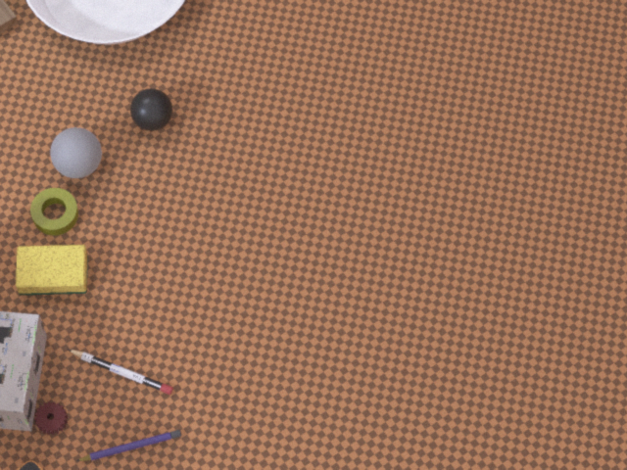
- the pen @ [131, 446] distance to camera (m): 2.2
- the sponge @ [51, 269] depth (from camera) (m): 2.2
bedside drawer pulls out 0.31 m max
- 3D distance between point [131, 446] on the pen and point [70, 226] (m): 0.3
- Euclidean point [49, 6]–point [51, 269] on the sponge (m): 0.4
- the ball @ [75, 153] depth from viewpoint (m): 2.3
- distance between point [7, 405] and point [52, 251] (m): 0.2
